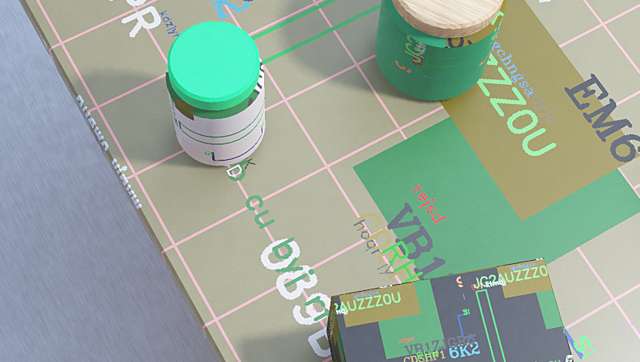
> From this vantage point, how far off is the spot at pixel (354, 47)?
About 80.2 cm.
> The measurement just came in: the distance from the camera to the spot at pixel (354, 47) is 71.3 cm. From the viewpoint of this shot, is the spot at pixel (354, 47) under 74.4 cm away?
Yep
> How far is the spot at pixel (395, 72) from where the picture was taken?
68.2 cm.
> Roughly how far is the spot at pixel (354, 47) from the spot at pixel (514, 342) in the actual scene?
23.1 cm
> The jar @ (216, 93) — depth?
60.1 cm.
